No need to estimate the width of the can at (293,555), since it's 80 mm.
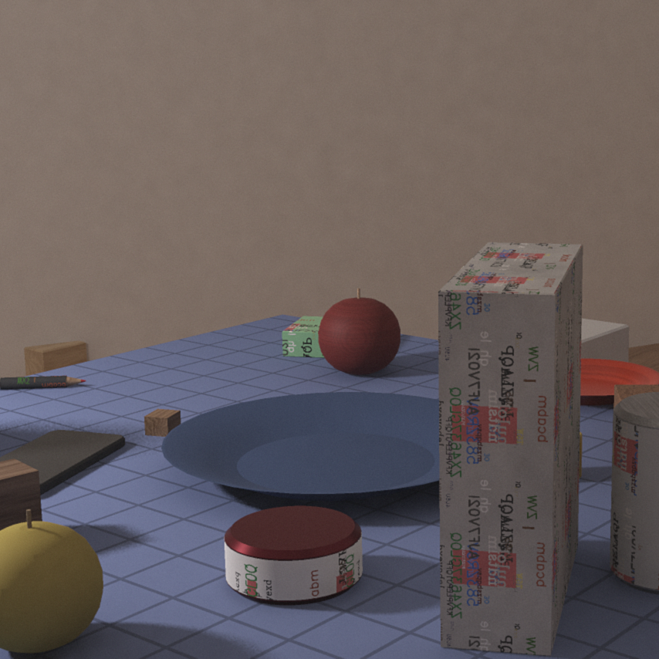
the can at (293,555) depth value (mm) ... 780
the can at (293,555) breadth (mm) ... 80
